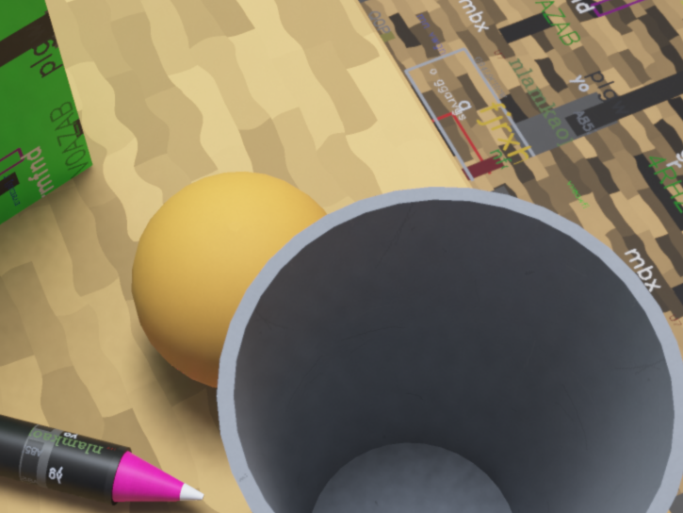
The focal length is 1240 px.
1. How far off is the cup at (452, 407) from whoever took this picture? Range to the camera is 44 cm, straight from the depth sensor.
44 cm
